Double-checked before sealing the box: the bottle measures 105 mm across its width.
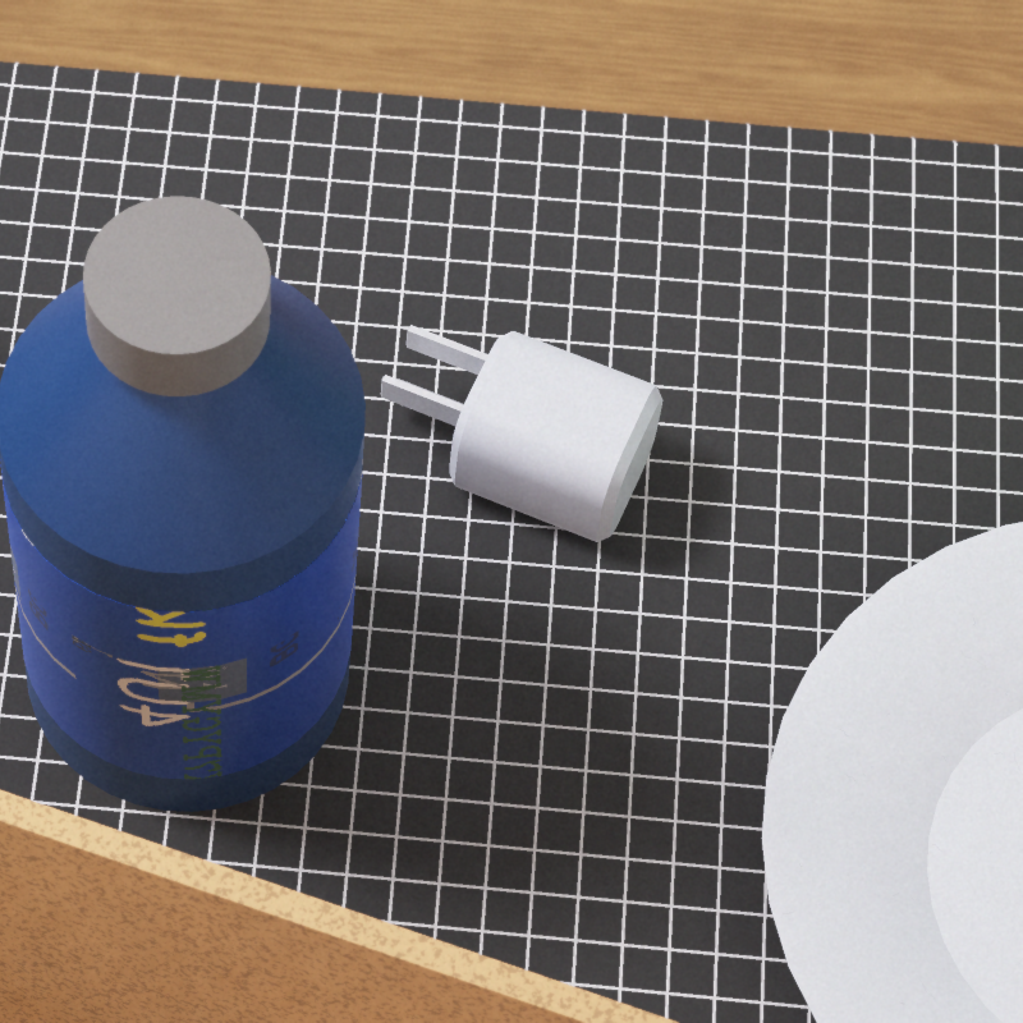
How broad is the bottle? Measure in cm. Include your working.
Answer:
Real size ≈ 10.5 cm (given)
No estimate is needed, so the answer is 10.5 cm.
